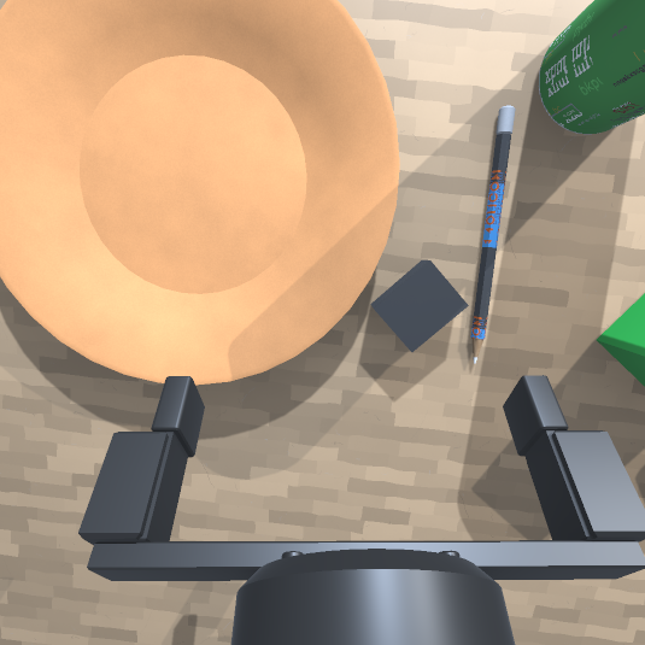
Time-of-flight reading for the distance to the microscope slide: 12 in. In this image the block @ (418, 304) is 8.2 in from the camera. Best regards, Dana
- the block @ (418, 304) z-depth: 8.2 in
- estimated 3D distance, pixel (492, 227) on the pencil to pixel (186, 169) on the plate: 6.4 in
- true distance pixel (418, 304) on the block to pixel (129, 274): 6.1 in
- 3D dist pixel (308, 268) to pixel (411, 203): 2.6 in
